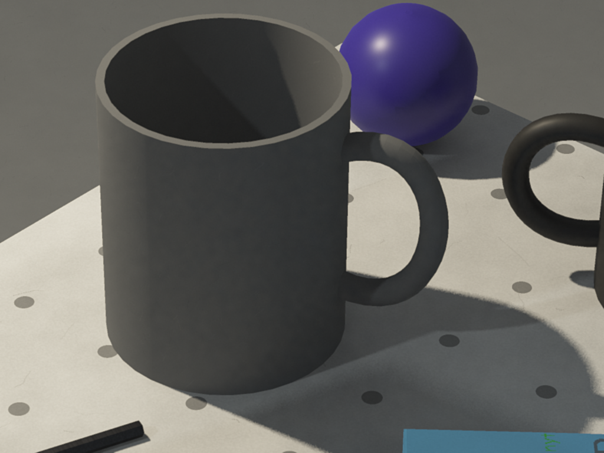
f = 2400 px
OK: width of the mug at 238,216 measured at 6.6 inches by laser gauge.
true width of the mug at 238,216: 6.6 inches
